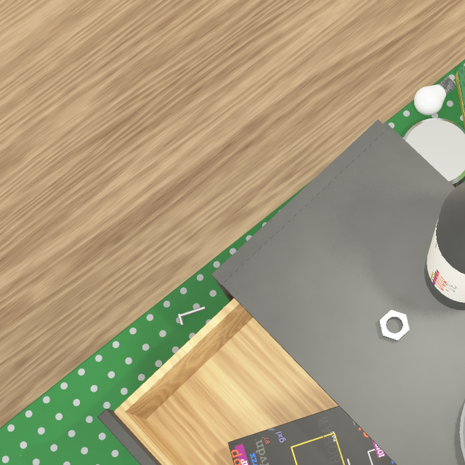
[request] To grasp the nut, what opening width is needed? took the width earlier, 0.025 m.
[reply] From what you told me, 0.025 m.
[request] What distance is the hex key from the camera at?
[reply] The camera is 0.984 m from the hex key.
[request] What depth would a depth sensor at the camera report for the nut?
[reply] The camera is 0.83 m from the nut.
